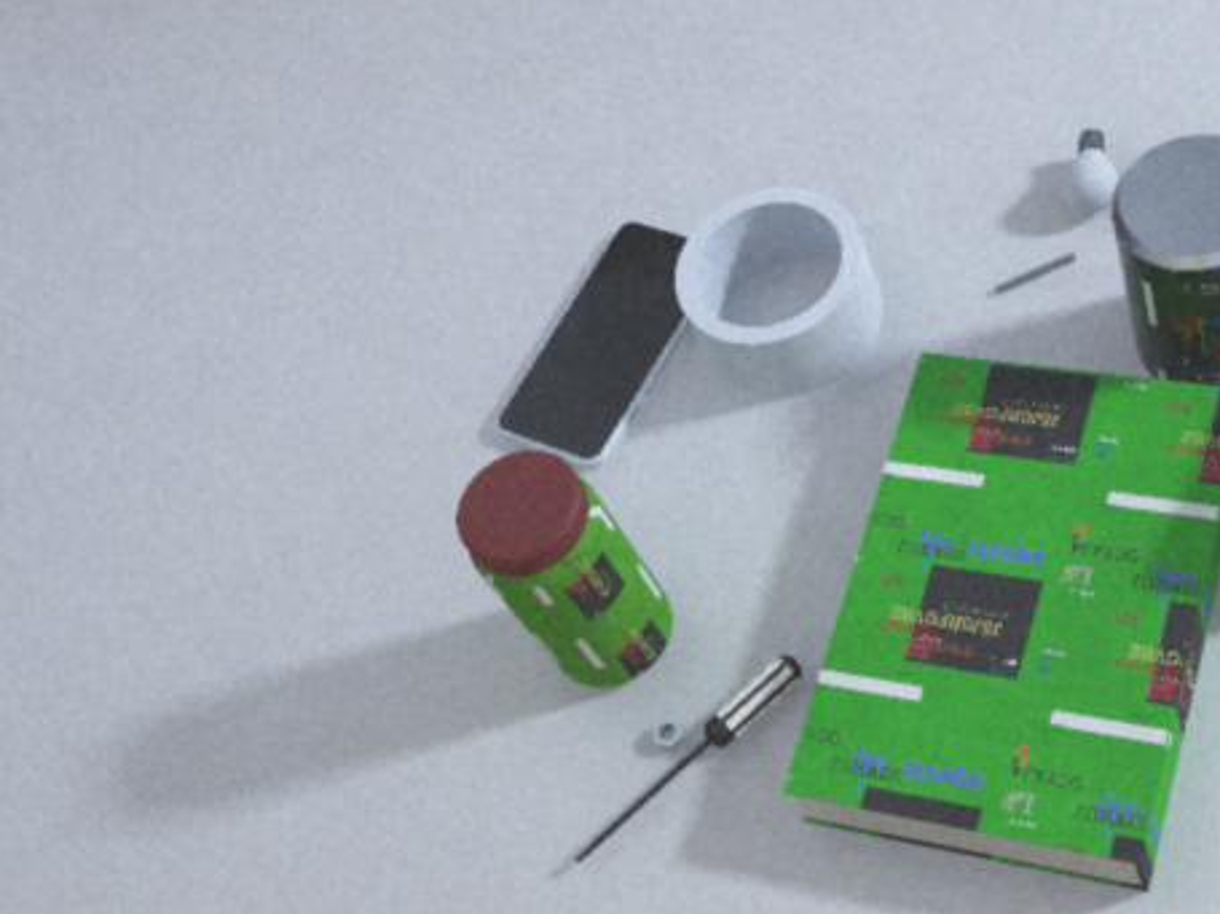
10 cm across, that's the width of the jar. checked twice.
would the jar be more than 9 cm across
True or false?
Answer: True
